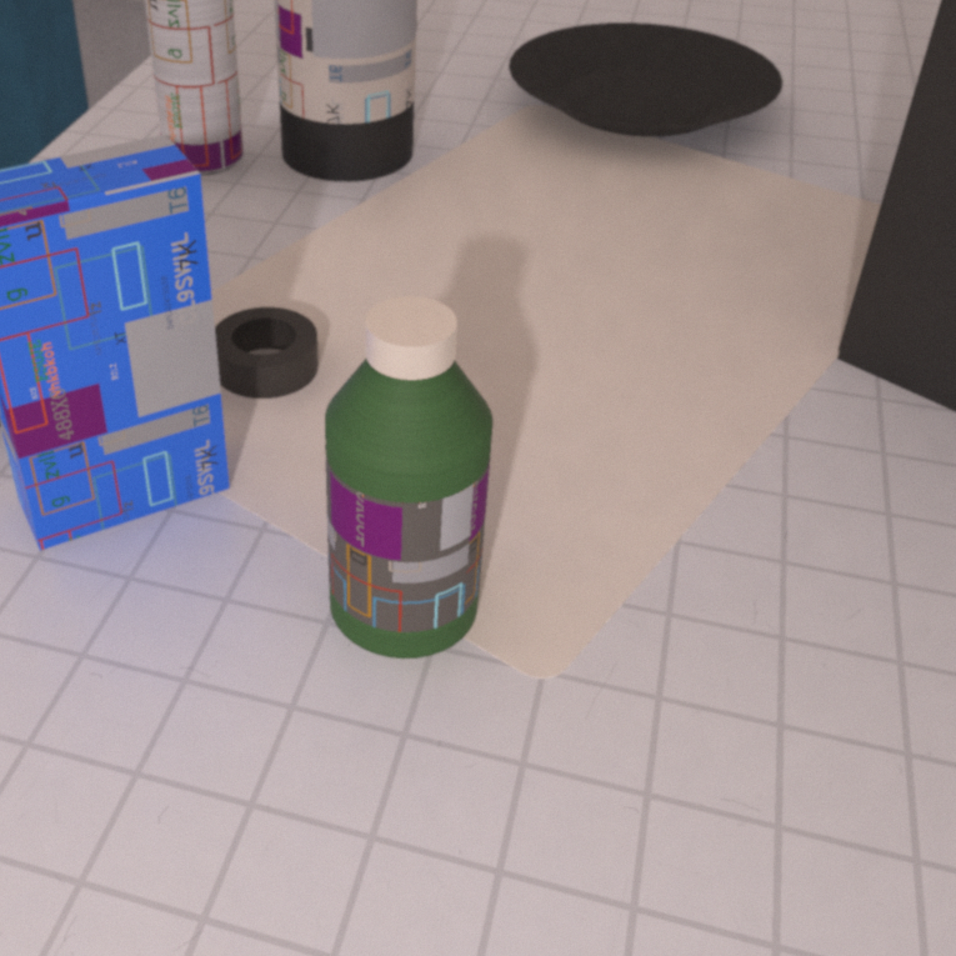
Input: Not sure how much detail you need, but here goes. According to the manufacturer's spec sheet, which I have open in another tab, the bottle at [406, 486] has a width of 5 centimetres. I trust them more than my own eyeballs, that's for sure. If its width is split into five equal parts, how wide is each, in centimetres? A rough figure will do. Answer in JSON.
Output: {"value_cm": 1}
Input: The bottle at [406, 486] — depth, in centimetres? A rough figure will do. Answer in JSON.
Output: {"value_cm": 36}
